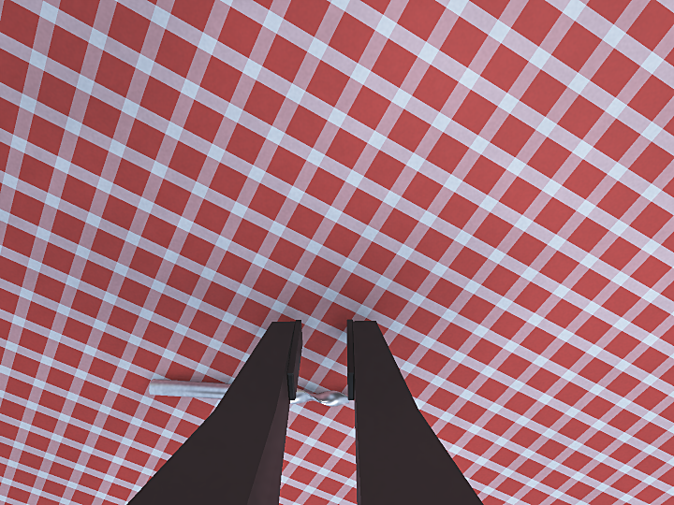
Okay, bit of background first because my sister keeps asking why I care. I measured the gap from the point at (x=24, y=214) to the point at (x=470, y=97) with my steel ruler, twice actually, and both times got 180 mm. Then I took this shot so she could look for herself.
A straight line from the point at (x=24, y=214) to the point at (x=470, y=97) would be 180 mm long.
